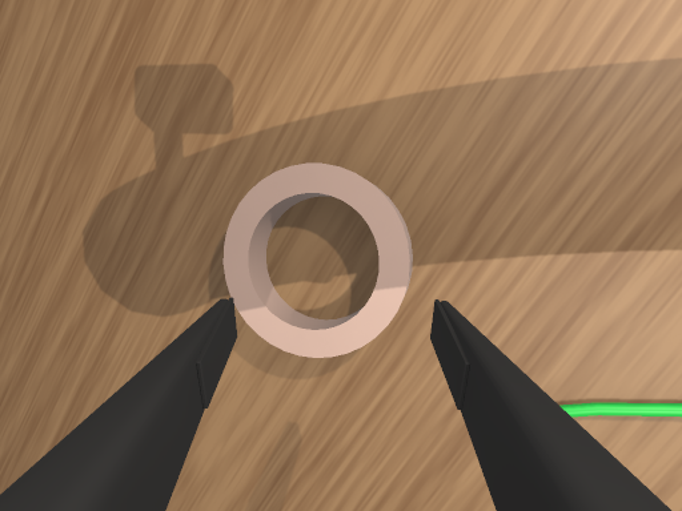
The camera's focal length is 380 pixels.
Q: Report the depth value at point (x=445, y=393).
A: 22.3 cm
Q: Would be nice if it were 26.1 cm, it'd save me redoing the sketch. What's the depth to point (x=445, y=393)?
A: 22.3 cm
